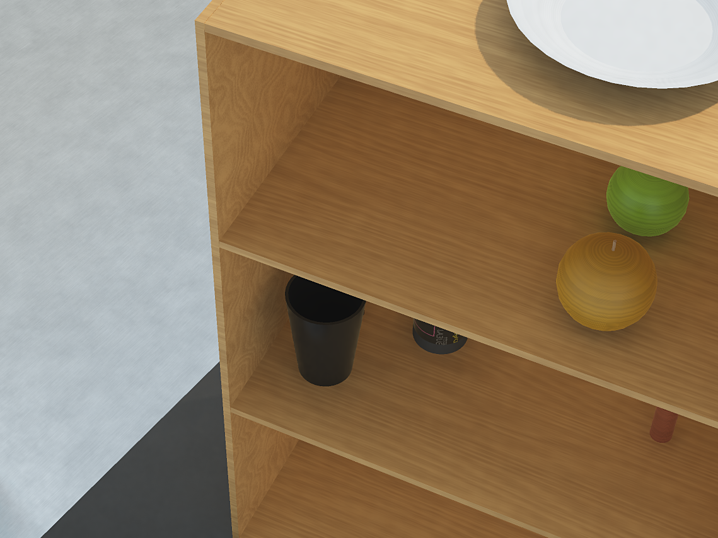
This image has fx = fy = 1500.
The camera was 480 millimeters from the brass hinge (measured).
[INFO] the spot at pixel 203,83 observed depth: 1144 millimeters
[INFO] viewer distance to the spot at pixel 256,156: 1286 millimeters
